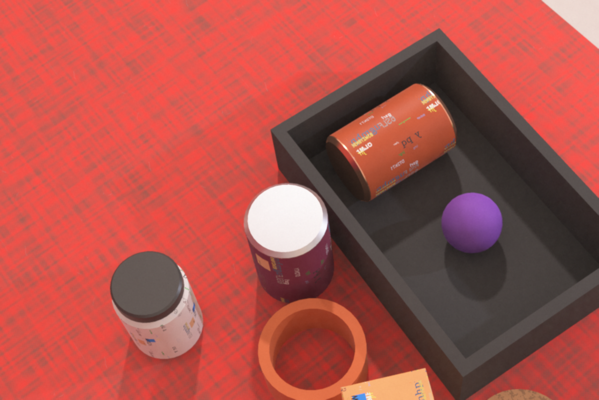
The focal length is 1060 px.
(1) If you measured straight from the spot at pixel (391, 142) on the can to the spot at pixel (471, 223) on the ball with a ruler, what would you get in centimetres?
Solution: 10.7
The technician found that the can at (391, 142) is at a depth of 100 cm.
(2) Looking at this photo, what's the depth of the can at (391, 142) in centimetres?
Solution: 100
